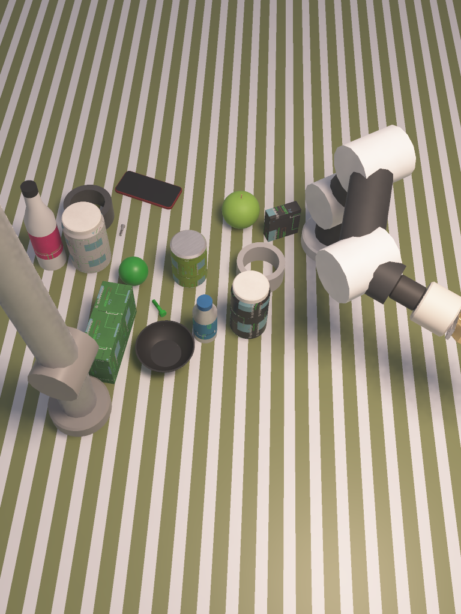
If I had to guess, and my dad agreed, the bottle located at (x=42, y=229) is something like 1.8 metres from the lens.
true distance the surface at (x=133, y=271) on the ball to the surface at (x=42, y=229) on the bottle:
0.2 metres
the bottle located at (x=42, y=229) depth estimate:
1.36 metres
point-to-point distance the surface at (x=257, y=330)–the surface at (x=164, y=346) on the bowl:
0.19 metres
